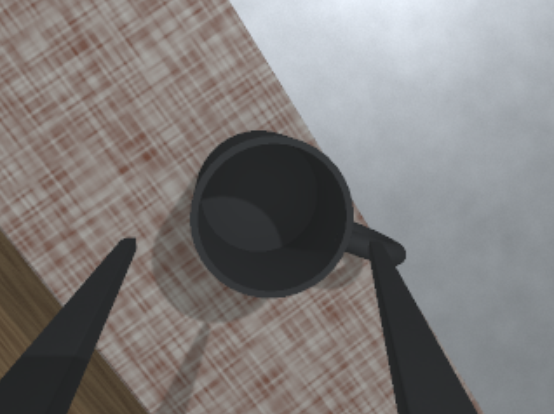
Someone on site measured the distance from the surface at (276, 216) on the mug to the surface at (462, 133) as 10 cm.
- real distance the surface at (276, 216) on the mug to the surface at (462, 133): 10 cm
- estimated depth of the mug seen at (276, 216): 28.5 cm
